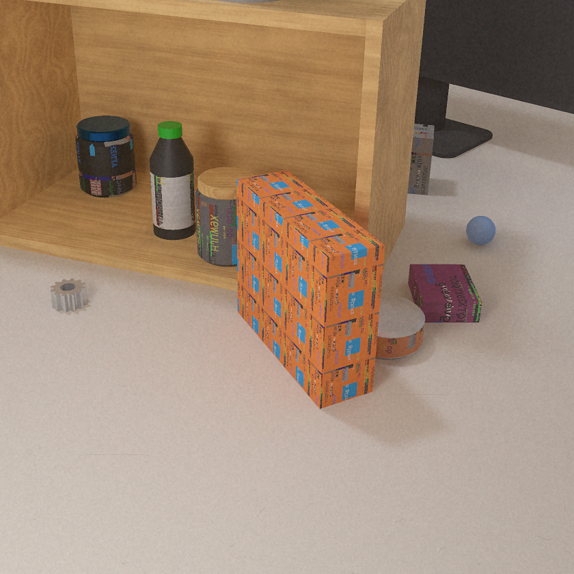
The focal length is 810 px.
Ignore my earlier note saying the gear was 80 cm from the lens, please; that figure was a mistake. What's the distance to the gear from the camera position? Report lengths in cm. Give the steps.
Actual size ≈ 3.8 cm
Edge pixels: (51, 297), (86, 293)
Size in pixels = √((86 − 51)² + (297 − 293)²) = 35 px
Distance = focal length × actual size / size in pixels = 810 × 3.8 / 35 = 87.9 cm
